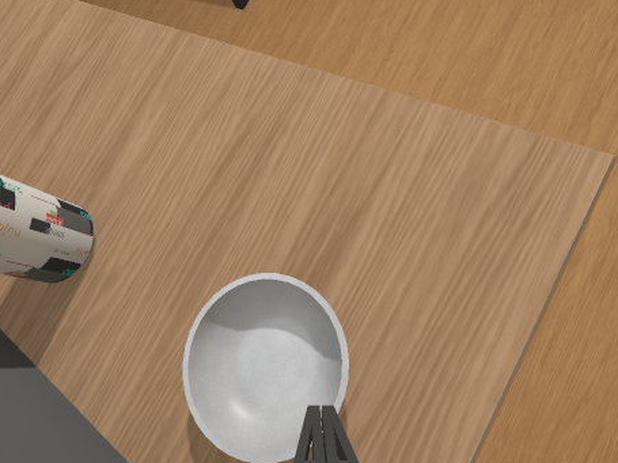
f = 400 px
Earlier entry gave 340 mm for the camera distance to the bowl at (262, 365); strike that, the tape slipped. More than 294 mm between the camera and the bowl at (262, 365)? No.
